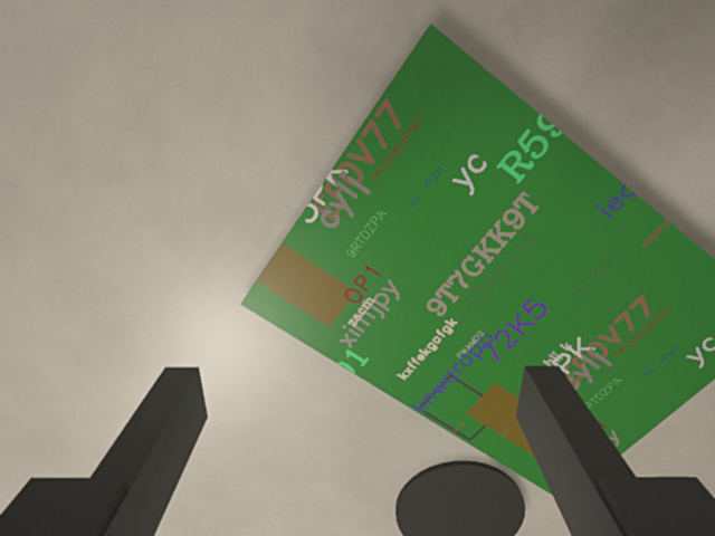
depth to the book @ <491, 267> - 22.2 centimetres
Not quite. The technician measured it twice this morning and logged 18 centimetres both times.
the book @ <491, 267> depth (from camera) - 18 centimetres
